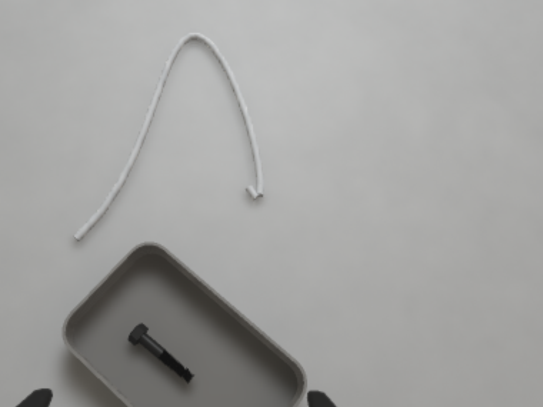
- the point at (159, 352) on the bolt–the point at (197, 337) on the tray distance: 1.1 inches
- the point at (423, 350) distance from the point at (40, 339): 10.5 inches
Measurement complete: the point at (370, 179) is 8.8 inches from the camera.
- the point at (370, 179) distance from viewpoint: 8.8 inches
